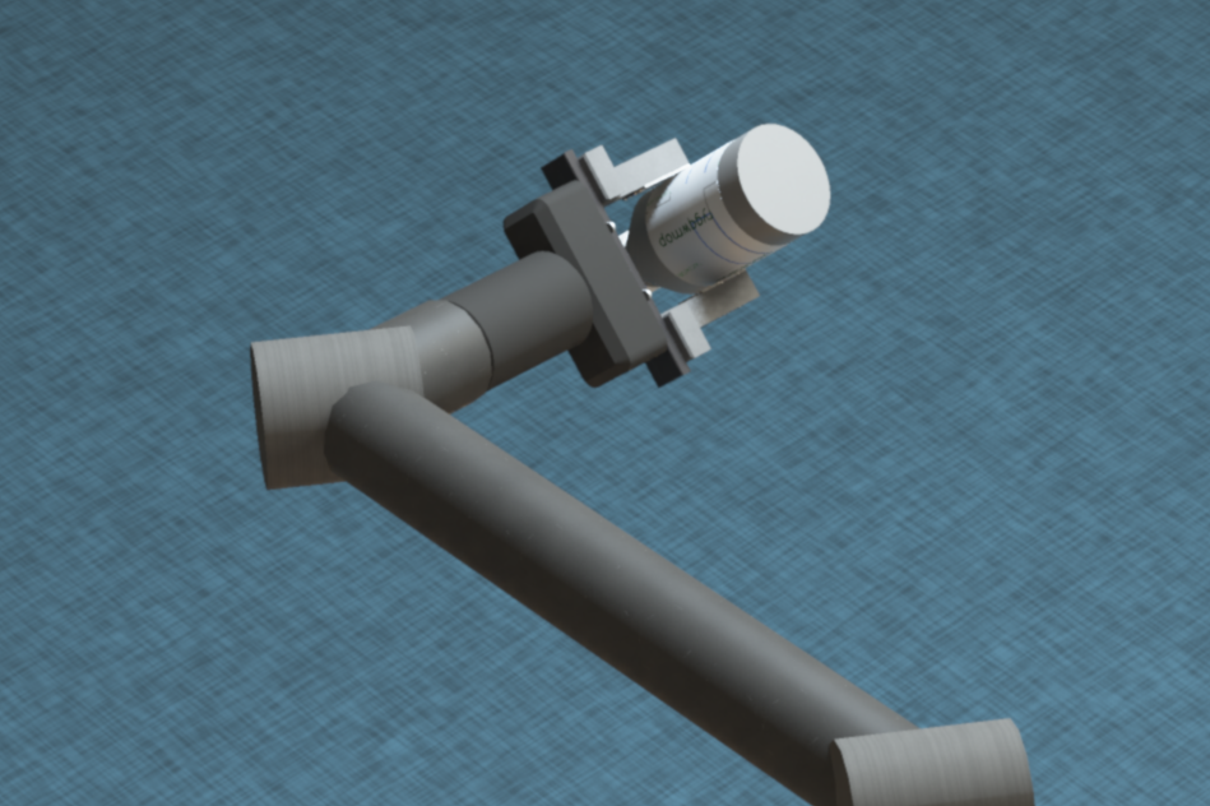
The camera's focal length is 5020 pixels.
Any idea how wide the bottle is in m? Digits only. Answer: 0.05
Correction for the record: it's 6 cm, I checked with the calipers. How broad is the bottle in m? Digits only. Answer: 0.06
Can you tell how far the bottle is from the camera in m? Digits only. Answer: 2.61
